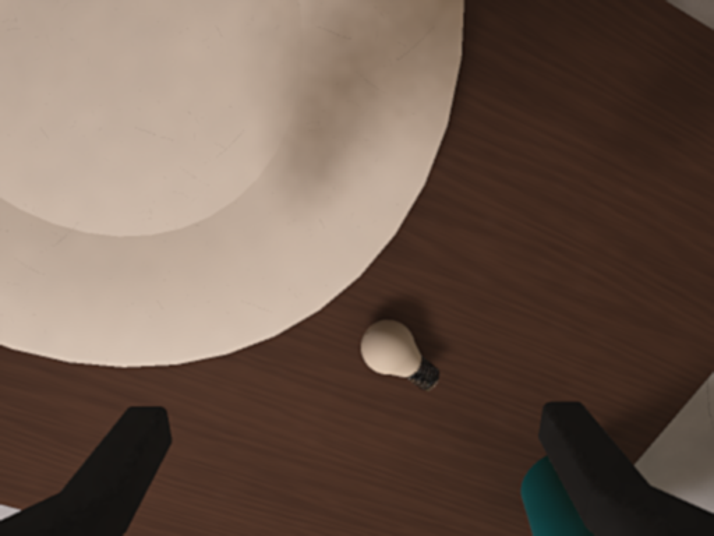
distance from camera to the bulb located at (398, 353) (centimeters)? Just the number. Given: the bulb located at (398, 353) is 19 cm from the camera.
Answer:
19
